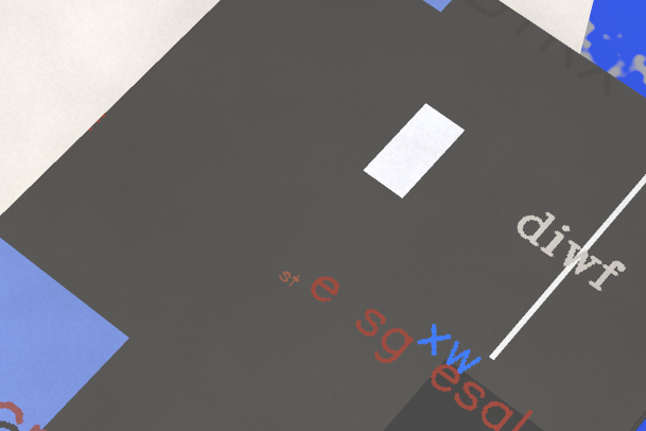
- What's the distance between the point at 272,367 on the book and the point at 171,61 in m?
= 0.078
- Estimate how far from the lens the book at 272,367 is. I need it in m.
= 0.394
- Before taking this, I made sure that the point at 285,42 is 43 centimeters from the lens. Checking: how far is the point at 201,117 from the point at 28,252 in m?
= 0.049
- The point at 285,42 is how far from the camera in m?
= 0.43
